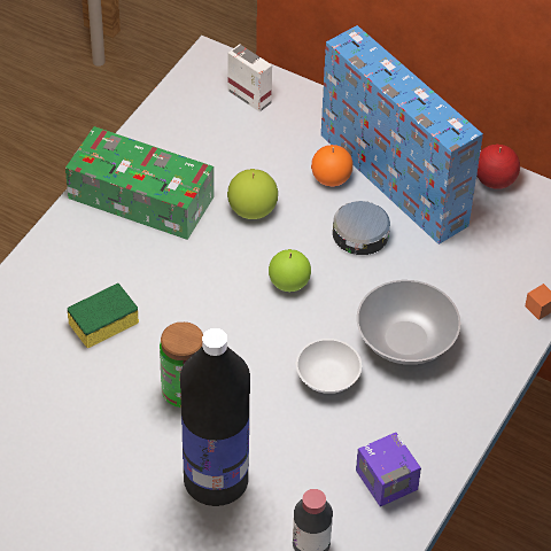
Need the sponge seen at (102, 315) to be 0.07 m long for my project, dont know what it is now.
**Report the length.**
0.09 m

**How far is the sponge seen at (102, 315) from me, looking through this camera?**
2.62 m

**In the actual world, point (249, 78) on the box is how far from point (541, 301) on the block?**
0.6 m

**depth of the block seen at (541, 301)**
2.65 m

